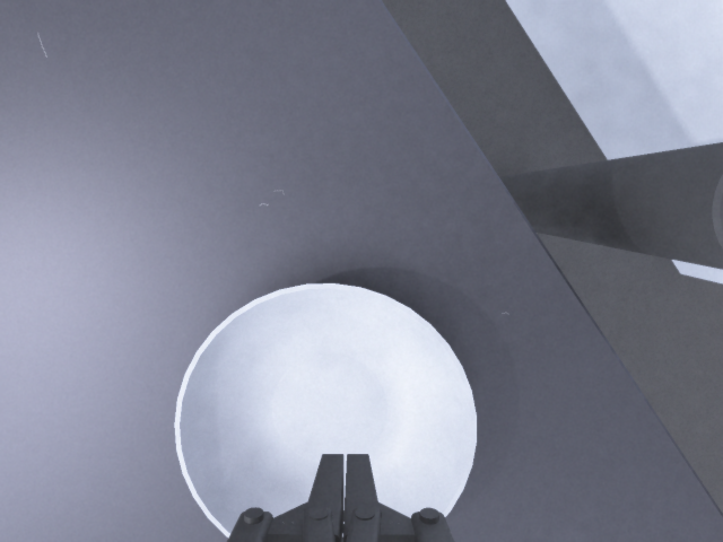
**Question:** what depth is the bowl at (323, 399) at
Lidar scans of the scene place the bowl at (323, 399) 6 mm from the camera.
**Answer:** About 389 mm, going by the photo. Is 6 mm a typo?

